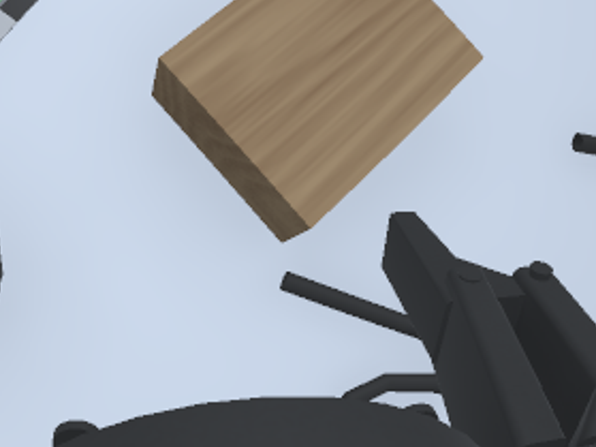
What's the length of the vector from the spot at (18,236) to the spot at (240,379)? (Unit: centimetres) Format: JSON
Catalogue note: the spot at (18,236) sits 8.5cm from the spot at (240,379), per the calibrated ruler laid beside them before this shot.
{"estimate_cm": 8.5}
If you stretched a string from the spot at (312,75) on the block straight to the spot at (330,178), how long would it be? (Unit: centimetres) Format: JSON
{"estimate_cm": 3.2}
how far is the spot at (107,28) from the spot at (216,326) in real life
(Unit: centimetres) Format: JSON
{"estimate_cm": 10.7}
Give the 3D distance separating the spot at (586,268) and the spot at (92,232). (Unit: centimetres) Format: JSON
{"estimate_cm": 18.8}
